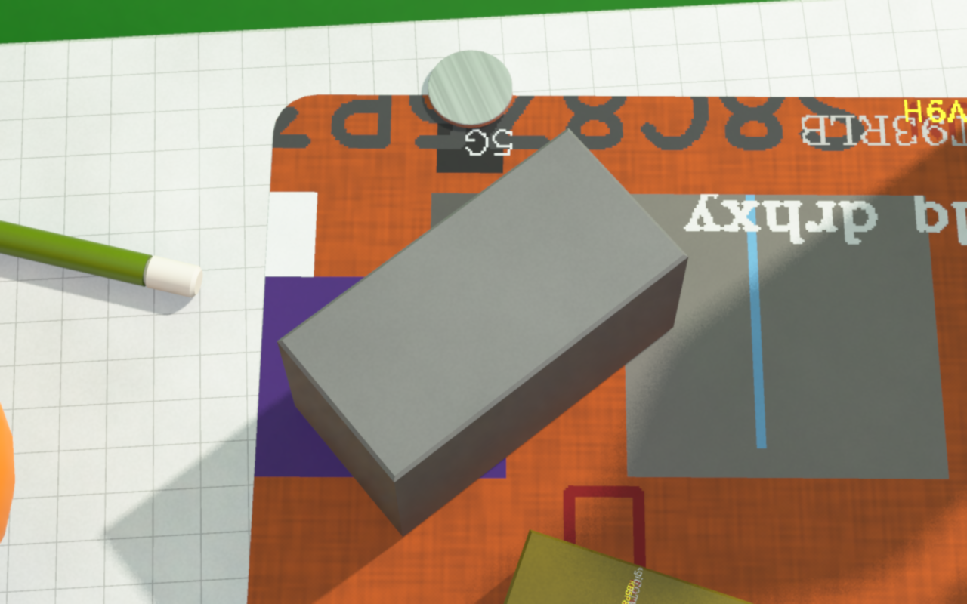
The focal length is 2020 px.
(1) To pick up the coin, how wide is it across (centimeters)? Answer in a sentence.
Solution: The span of the coin from edge to edge is 2.3 cm.
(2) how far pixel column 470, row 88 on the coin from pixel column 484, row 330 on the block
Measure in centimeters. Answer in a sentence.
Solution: The straight-line distance between pixel column 470, row 88 on the coin and pixel column 484, row 330 on the block is 9.8 cm.
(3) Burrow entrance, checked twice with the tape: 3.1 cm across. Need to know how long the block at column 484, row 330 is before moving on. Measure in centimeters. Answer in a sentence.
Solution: The longest visible dimension of the block at column 484, row 330 is 9.5 cm.
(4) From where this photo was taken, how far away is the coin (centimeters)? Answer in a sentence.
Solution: The distance from the camera to the coin is 54.1 cm.
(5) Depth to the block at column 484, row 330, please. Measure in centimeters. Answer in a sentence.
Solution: The depth at the block at column 484, row 330 is 46.7 cm.
